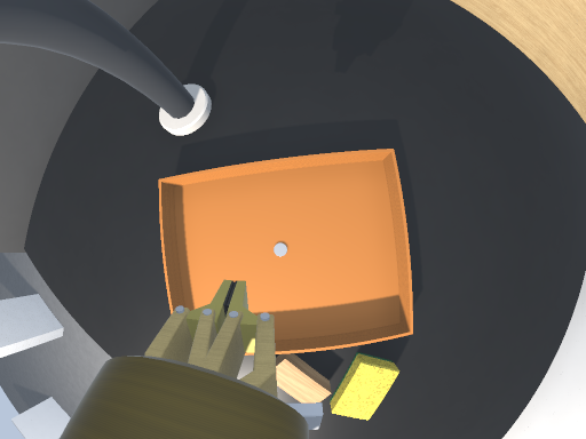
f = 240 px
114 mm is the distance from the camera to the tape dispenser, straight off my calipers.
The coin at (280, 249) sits 323 mm from the camera.
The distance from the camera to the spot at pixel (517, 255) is 307 mm.
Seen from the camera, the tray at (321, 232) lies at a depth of 325 mm.
